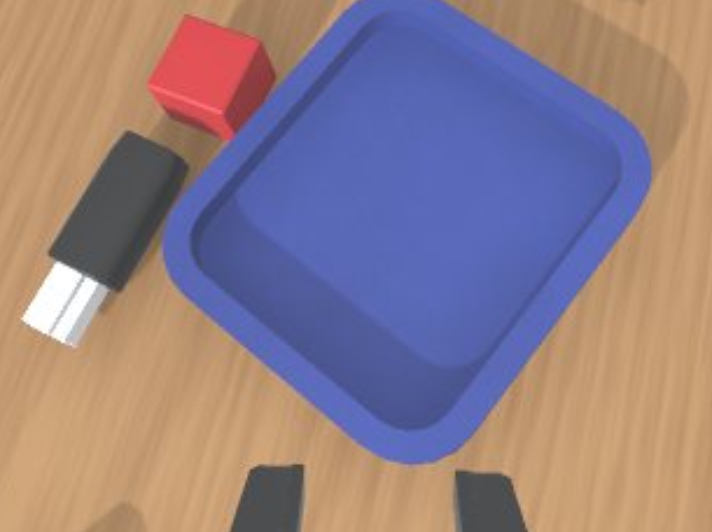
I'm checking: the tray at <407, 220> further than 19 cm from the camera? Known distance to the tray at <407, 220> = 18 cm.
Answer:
nope
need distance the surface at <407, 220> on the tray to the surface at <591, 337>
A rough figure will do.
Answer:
~4 cm
